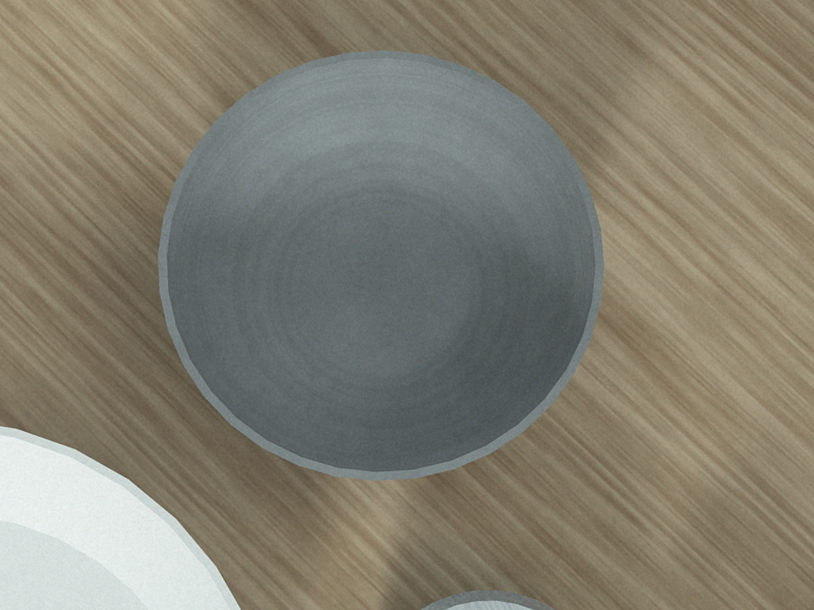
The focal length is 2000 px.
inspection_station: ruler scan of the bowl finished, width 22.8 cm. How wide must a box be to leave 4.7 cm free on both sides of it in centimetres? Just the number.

32.2

